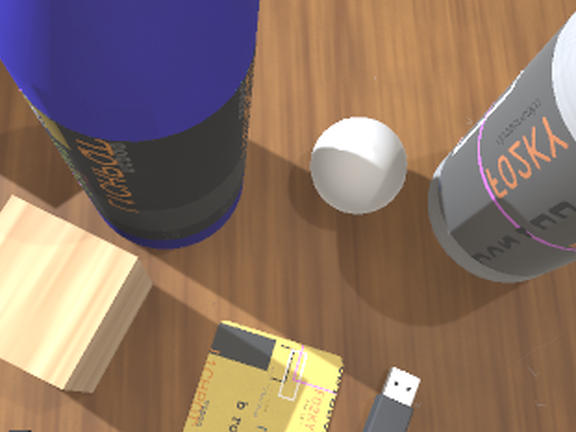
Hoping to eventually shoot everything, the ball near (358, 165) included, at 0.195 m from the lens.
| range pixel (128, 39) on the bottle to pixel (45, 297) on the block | 0.11 m |
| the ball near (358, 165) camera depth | 0.243 m |
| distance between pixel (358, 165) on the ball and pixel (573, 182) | 0.083 m |
